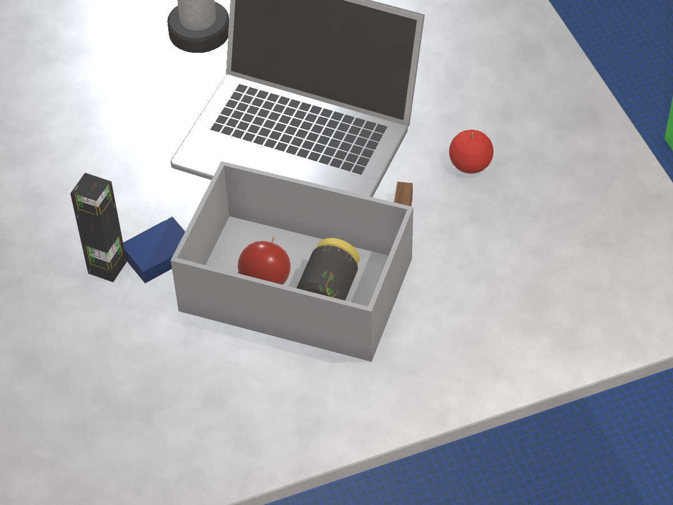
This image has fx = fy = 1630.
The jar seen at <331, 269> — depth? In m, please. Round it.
2.4 m

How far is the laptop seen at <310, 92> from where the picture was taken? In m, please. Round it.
2.7 m

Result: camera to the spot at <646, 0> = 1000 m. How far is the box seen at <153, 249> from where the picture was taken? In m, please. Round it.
2.4 m

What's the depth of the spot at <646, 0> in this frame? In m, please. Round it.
1000 m can't be right. It looks like about 4.1 m.

